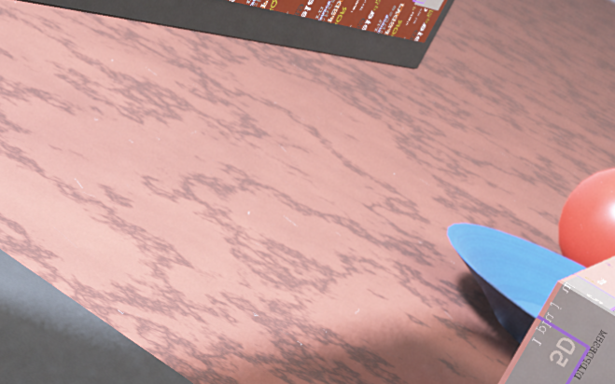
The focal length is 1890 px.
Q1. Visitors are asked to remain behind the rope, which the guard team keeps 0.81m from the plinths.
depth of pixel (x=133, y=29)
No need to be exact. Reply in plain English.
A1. It's about 1.08m away.

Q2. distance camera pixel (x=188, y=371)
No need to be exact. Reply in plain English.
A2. Looks like 0.59m.

